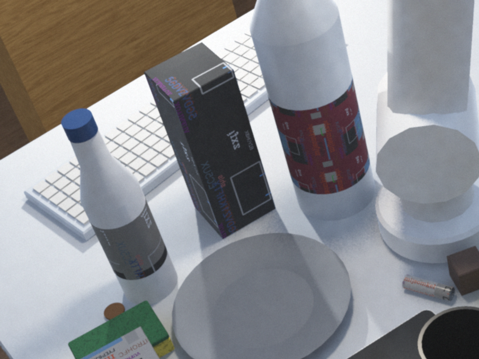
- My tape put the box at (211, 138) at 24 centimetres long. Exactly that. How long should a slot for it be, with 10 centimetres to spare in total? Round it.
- 34 centimetres
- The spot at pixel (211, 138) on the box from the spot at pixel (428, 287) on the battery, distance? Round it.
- 31 centimetres
